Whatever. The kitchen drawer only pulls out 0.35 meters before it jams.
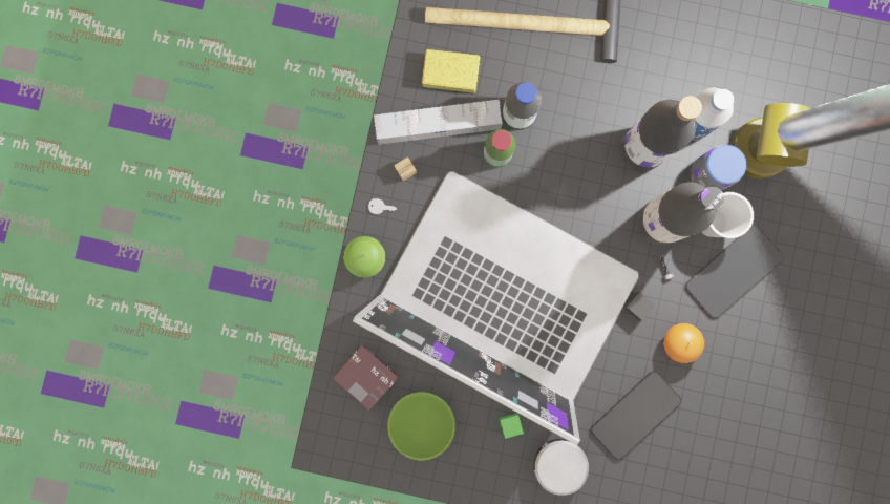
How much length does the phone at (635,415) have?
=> 0.14 meters
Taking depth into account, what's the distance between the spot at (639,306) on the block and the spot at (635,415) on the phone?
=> 0.18 meters
